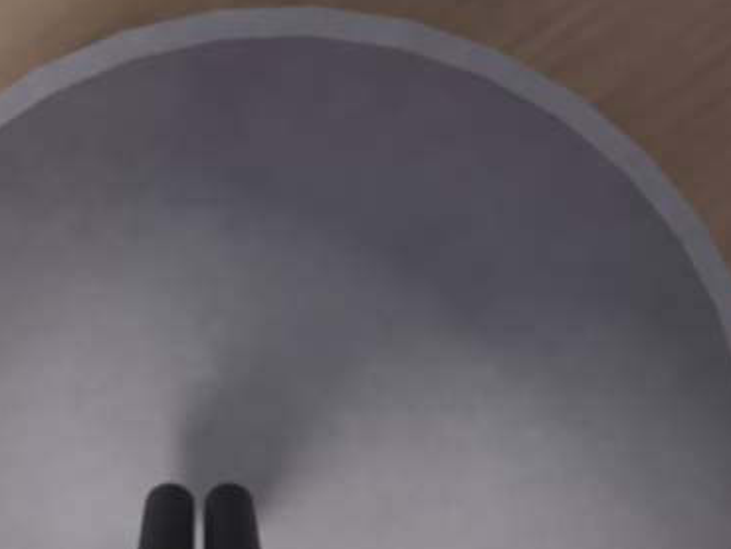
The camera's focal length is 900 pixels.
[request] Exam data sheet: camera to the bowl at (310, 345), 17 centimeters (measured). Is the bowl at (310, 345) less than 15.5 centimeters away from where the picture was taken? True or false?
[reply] False
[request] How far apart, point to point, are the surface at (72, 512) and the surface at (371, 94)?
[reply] About 9.7 centimeters
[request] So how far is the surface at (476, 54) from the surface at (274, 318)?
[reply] About 6.2 centimeters
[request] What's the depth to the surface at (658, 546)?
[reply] About 16.6 centimeters
